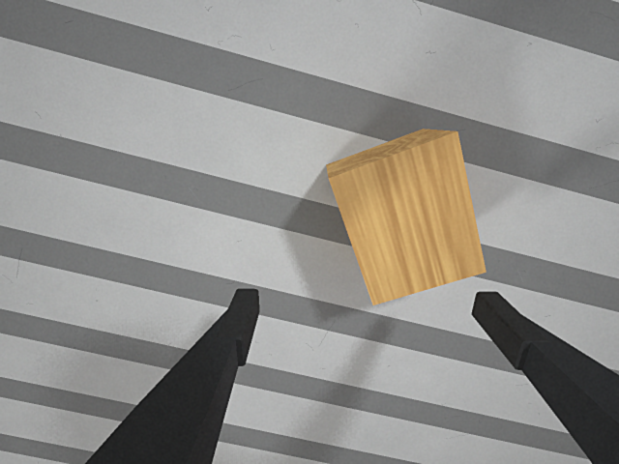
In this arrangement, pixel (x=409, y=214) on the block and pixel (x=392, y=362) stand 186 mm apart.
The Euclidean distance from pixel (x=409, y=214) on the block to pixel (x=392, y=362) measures 186 mm.
